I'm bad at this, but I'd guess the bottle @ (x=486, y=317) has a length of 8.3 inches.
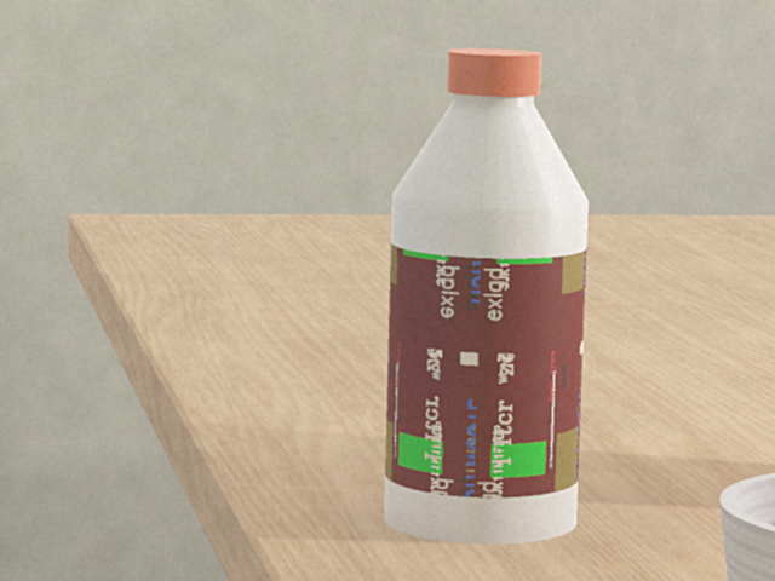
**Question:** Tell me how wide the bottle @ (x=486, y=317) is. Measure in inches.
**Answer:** 2.4 inches

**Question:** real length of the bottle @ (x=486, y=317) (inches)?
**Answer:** 6.1 inches

